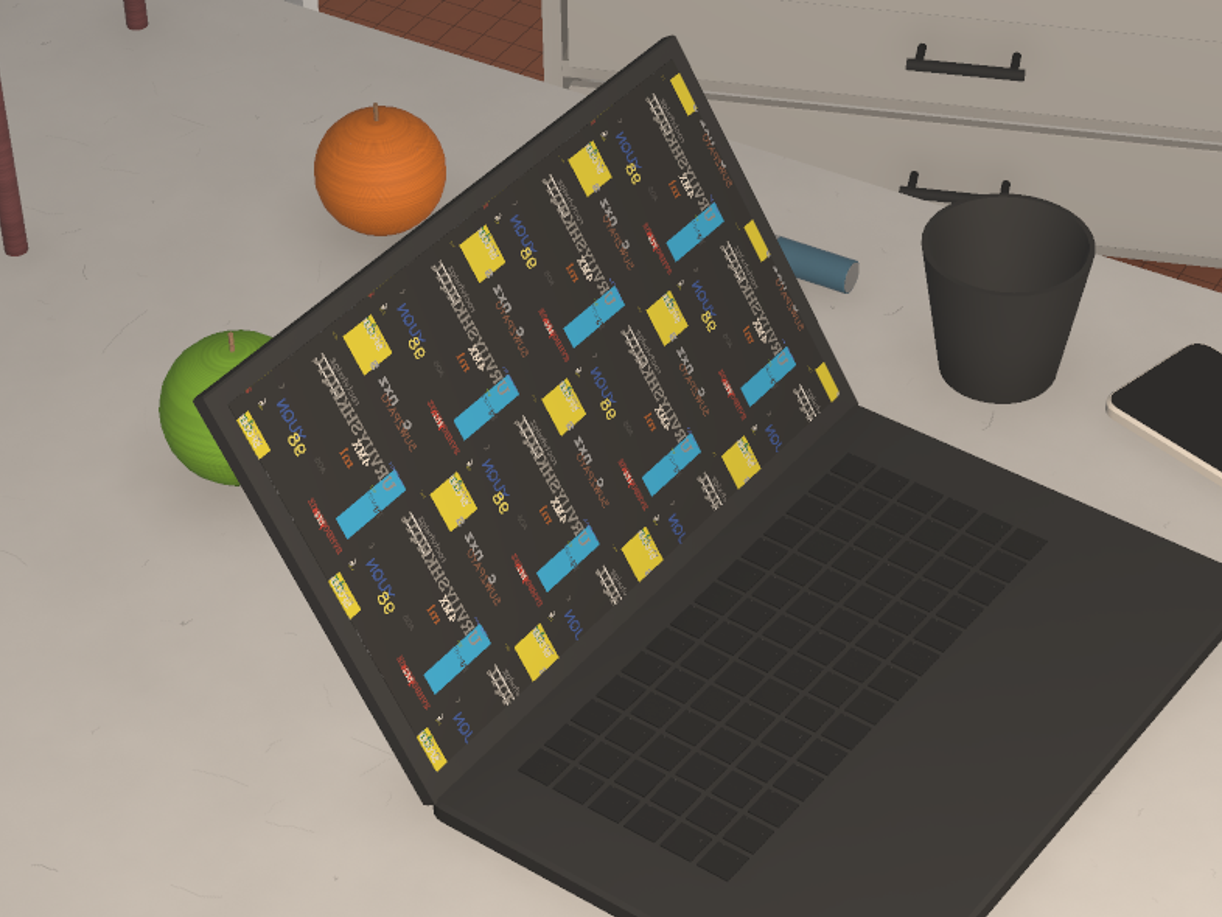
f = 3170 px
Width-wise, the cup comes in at 0.08 m.
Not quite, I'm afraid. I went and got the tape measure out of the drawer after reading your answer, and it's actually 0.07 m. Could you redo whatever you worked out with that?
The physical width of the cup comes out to 0.07 m.
